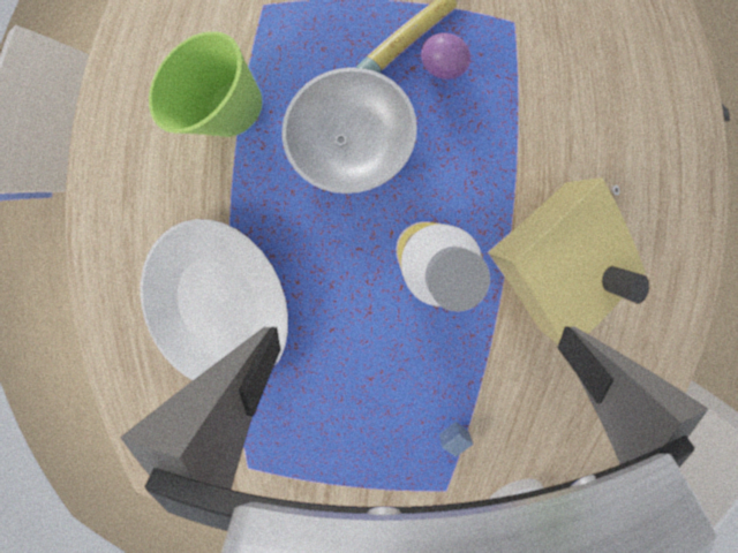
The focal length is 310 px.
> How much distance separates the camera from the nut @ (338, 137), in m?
0.245 metres
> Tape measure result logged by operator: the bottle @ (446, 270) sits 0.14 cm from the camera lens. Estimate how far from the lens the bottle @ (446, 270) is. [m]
Roughly 0.139 metres. The 0.14 cm figure must have the wrong number or unit.
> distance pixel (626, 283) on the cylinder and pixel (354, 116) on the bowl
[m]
0.26 metres
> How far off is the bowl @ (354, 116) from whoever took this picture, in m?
0.244 metres
